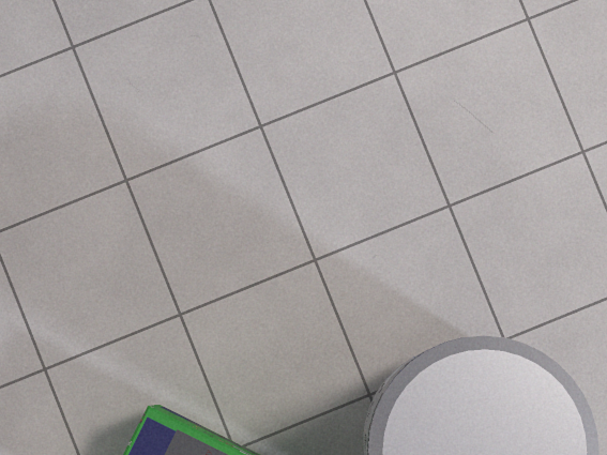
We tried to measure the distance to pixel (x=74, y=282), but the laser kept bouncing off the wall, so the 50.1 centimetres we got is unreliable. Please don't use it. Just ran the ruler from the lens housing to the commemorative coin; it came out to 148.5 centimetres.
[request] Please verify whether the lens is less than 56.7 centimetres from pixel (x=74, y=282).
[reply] No.
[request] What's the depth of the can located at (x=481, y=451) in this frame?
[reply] About 53.8 centimetres.
